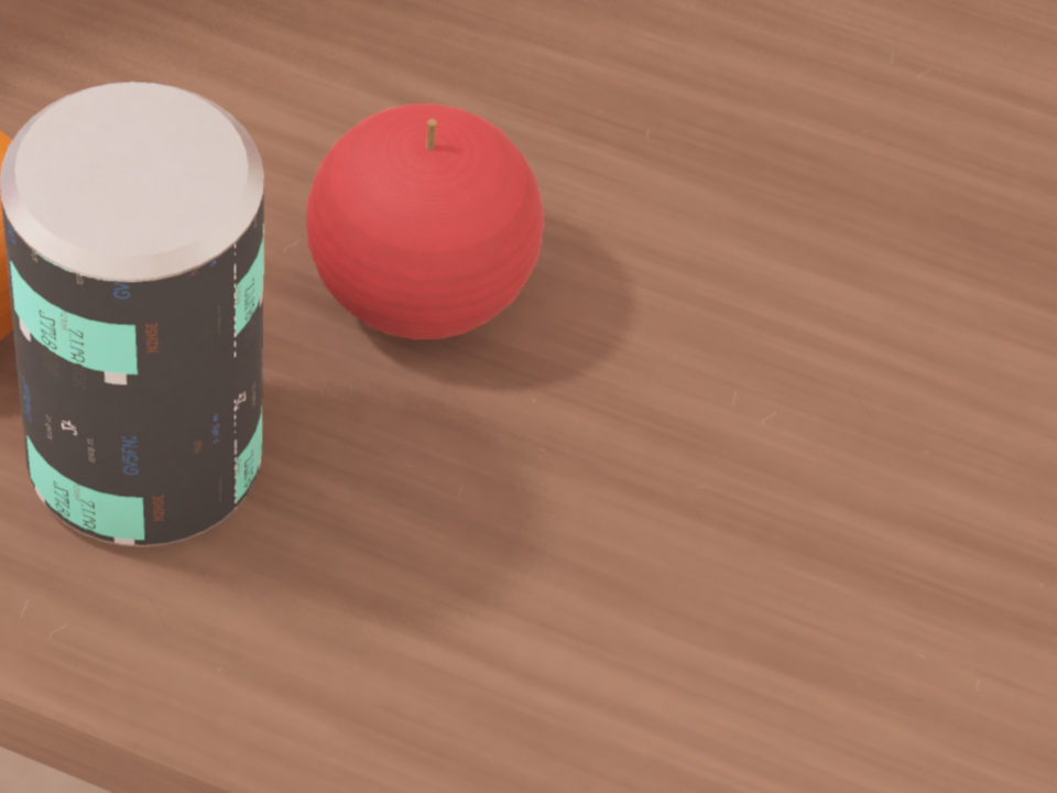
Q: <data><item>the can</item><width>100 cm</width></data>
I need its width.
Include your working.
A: 100 cm can't be right, so I'll go by the picture.
Distance ≈ 76.1 cm
Opposite edges: (12, 314), (262, 314)
Apparent span = 262 - 12 = 250 px
Focal length ≈ 2960 px
Actual span = distance · apparent span / focal length = 76.1 · 250 / 2960 = 6.4 cm
